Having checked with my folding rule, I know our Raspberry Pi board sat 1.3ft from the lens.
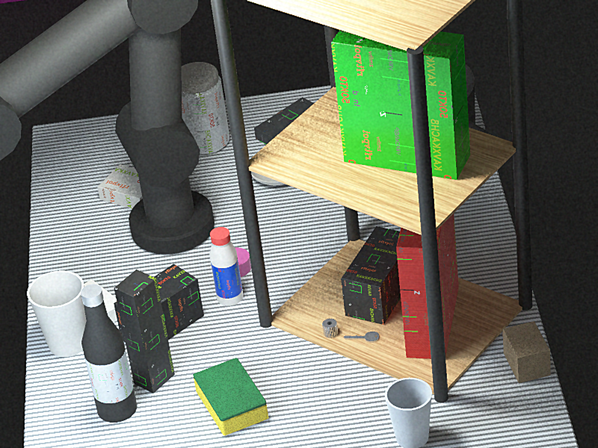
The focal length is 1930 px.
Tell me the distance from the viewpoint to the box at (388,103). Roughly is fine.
approx. 9ft
